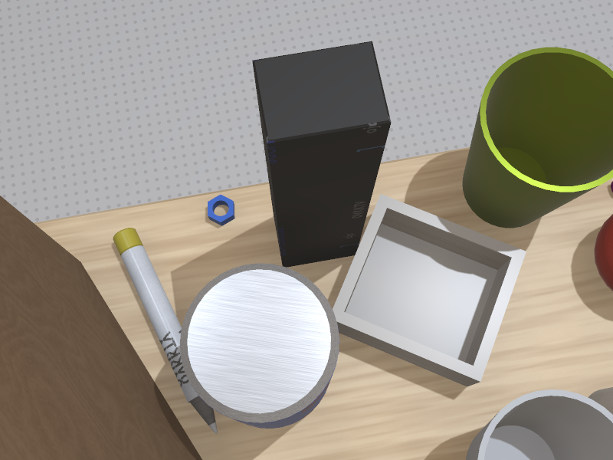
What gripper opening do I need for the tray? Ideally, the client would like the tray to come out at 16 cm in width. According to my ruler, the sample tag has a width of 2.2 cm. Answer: 9 cm
